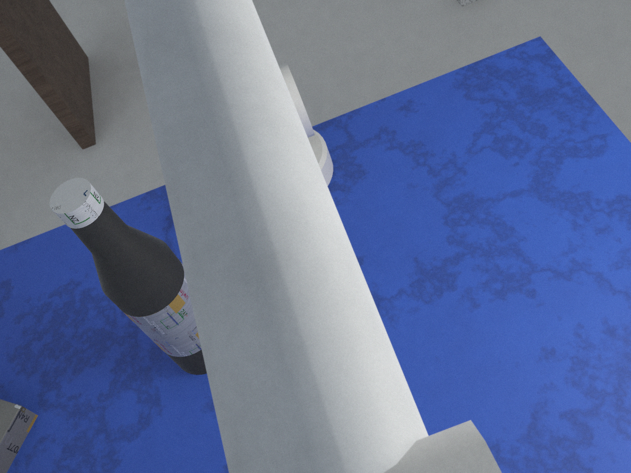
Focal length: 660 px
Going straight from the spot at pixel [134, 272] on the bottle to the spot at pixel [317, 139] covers 28 cm.
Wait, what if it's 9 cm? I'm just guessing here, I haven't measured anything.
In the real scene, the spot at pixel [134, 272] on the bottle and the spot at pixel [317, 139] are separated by 28 cm, point to point.
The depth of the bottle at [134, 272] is 48 cm.
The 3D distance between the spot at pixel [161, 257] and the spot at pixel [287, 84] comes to 21 cm.
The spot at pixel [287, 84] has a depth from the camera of 60 cm.
